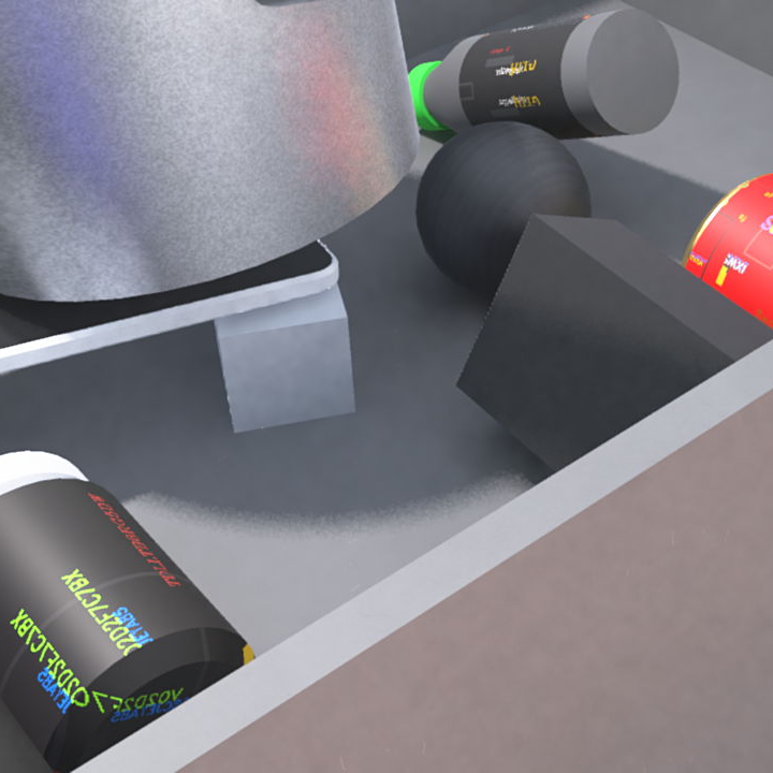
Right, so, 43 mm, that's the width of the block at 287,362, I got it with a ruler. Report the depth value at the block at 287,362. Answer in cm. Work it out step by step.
True size = 4.3 cm (given)
Opposite edges: (222, 369), (349, 346)
Size in the image = sqrt((349 - 222)^2 + (369 - 346)^2) = 129 px
Focal length ≈ 1430 px
Distance from the camera = focal length * true size / size in the image = 1430 * 4.3 / 129 = 47.7 cm
